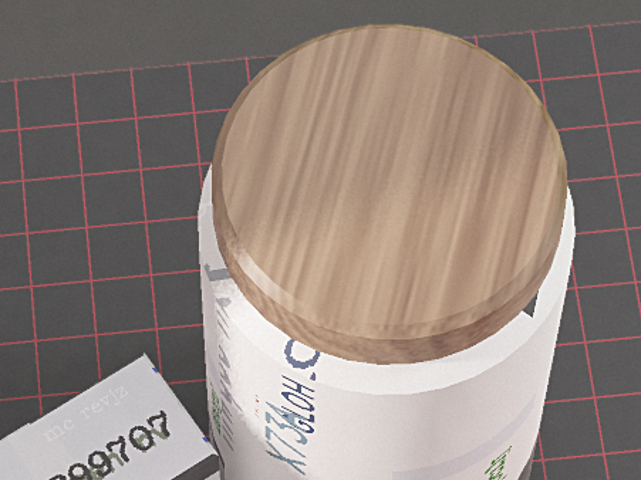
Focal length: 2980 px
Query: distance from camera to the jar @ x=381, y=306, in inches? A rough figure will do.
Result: 21in
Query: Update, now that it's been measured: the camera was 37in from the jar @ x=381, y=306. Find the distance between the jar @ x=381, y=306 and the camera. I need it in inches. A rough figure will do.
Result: 37in
